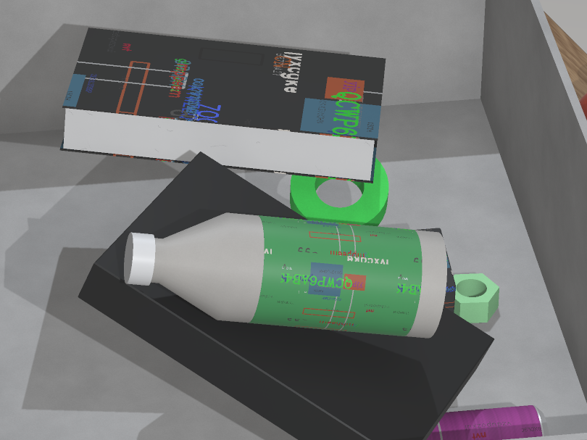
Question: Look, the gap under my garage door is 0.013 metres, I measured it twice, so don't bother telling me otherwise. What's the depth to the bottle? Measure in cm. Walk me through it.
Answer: True size ≈ 18.8 cm
Edges: (125, 257), (446, 286)
Size in the image = √((446 - 125)² + (286 - 257)²) = 322 px
Focal length ≈ 3180 px
Depth = focal length · true size / size in the image = 3180 · 18.8 / 322 = 185.7 cm
